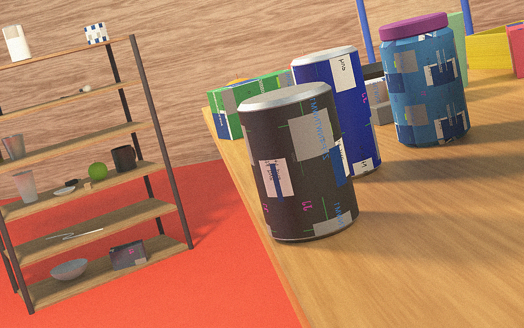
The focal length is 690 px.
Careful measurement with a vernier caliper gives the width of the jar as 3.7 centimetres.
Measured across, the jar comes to 3.7 centimetres.
